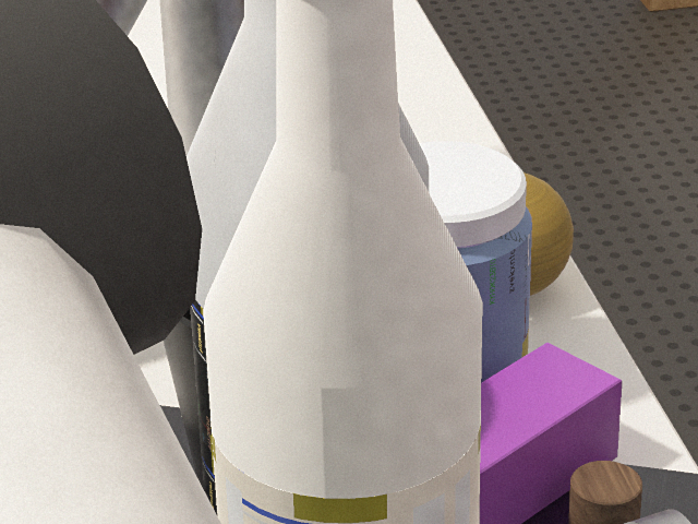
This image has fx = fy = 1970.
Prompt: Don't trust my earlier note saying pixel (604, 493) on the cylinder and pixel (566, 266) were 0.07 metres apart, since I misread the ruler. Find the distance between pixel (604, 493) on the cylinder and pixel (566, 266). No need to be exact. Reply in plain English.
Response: It's about 0.19 metres.

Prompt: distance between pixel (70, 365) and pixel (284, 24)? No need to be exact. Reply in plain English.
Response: The distance is about 0.15 metres.

